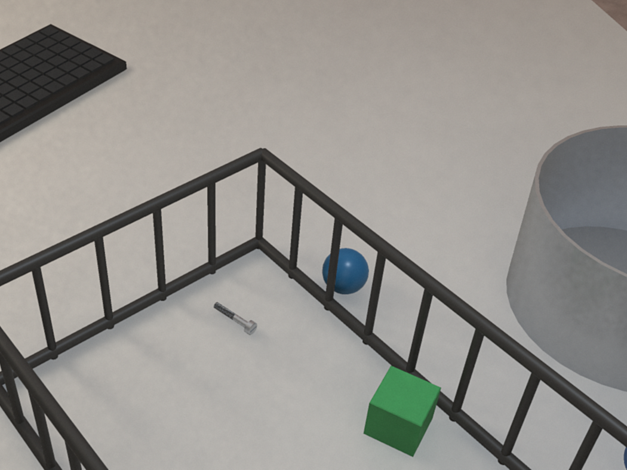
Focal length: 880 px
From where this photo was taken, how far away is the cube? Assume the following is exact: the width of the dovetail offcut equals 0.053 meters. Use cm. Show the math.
Real span ≈ 4.3 cm
Opposite edges: (372, 396), (429, 423)
Span in the image = √((429 - 372)² + (423 - 396)²) = 63 px
Distance from the camera = focal length × real span / span in the image = 880 × 4.3 / 63 = 60.1 cm
